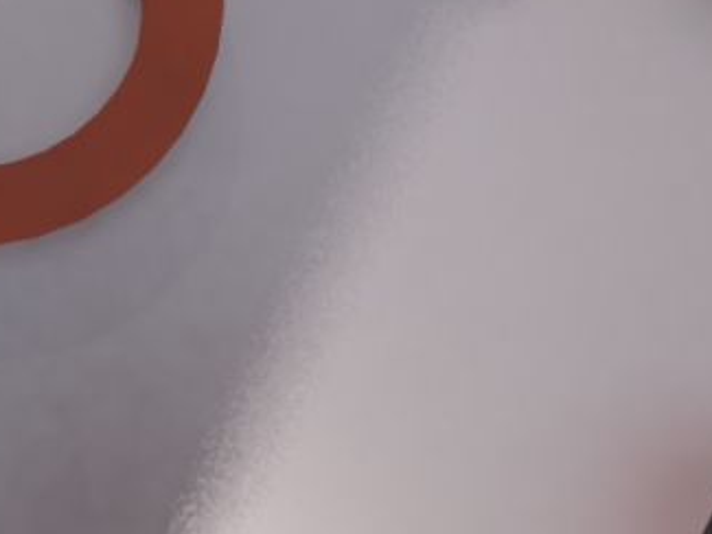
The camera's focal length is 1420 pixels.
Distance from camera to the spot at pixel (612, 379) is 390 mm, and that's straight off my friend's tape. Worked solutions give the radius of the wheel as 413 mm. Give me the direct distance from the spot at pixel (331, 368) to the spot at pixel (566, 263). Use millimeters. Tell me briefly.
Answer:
70 mm
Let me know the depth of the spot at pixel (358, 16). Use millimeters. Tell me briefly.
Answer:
The camera is 373 mm from the spot at pixel (358, 16).
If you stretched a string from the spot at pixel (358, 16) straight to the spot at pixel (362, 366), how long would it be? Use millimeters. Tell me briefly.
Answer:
It comes to 92 mm.
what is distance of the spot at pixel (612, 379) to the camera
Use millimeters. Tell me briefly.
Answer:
The camera is 390 mm from the spot at pixel (612, 379).
